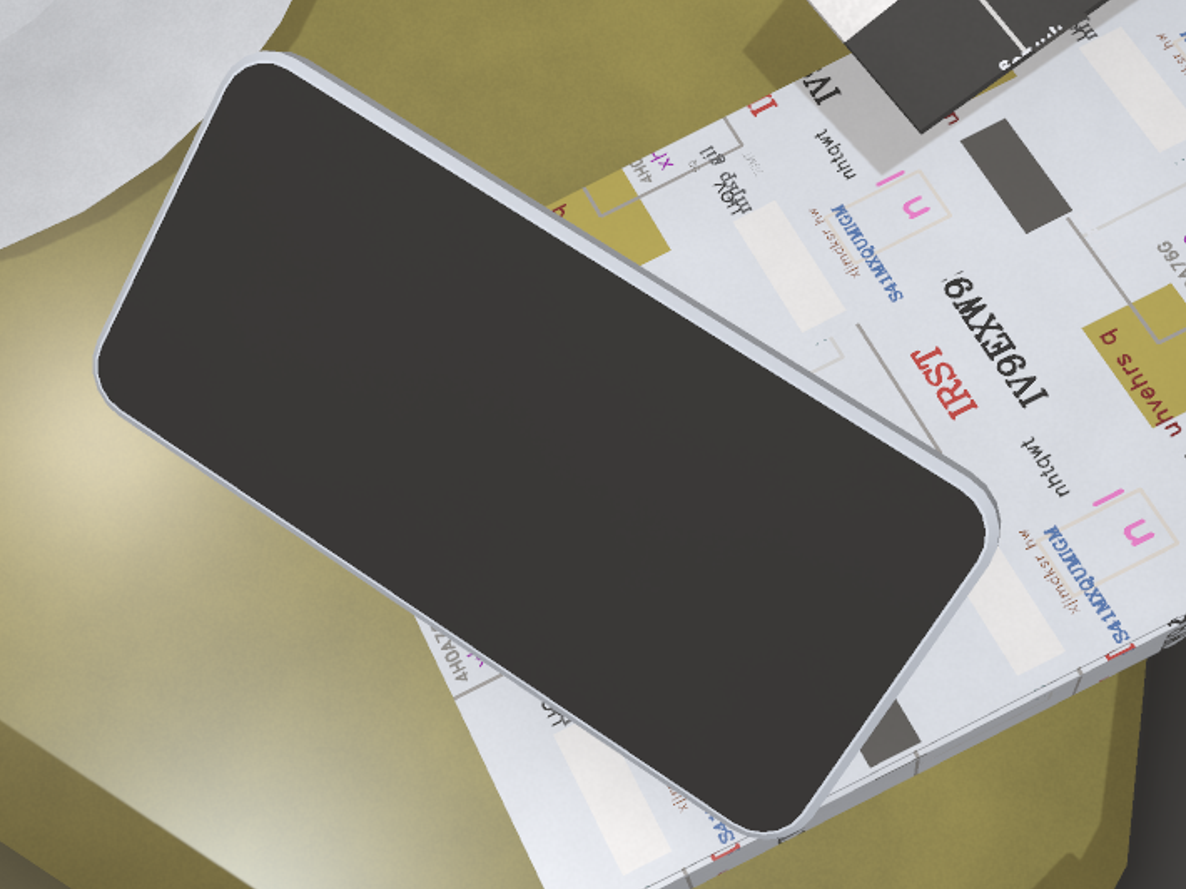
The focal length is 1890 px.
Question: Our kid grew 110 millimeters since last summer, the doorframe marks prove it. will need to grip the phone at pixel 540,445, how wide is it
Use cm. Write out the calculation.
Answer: Distance ≈ 32.1 cm
Endpoints: (420, 618), (641, 265)
Apparent span = √((641 − 420)² + (618 − 265)²) = 416 px
Actual span = distance × apparent span / focal length = 32.1 × 416 / 1890 = 7.1 cm
